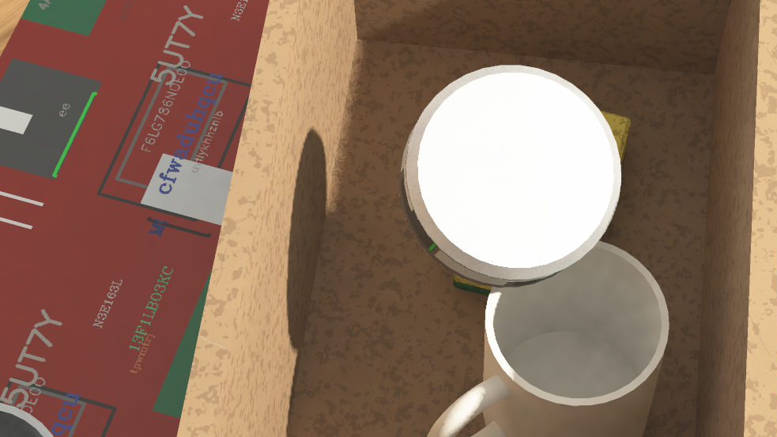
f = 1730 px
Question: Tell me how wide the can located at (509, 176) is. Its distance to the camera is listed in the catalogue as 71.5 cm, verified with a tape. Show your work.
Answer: Depth = 71.5 cm (your figure)
Edge pixels: (416, 125), (606, 230)
Size in pixels = sqrt((606 - 416)^2 + (230 - 125)^2) = 217 px
Actual size = depth * size in pixels / focal length = 71.5 * 217 / 1730 = 9.0 cm
